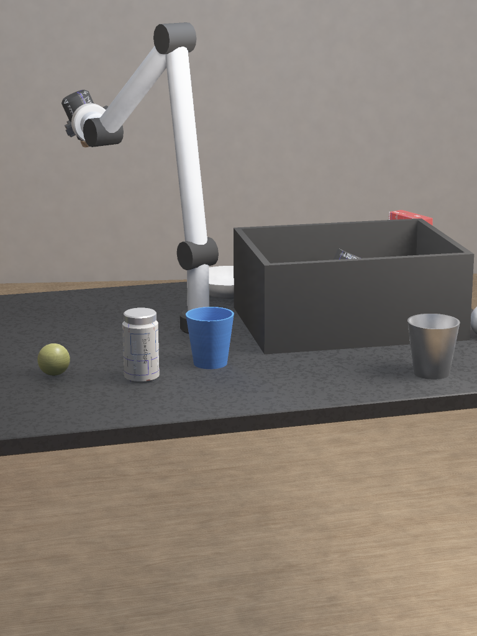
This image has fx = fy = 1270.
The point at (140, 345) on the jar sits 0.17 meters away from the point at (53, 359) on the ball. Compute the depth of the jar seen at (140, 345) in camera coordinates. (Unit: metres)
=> Approximately 2.32 meters
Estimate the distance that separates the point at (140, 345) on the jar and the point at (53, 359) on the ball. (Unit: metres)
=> 0.17 meters
